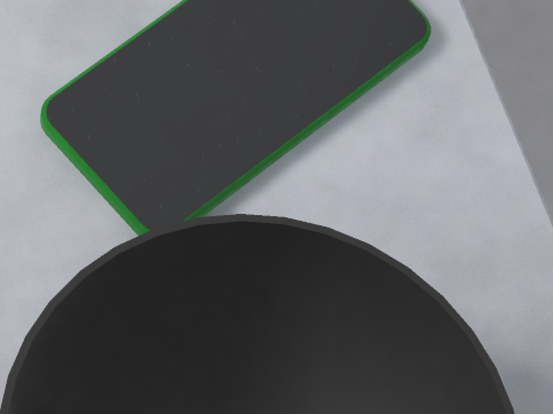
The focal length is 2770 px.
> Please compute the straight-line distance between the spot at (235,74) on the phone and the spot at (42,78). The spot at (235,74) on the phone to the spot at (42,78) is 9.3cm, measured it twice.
9.3cm
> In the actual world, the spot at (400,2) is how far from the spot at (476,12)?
I get 117.9cm.
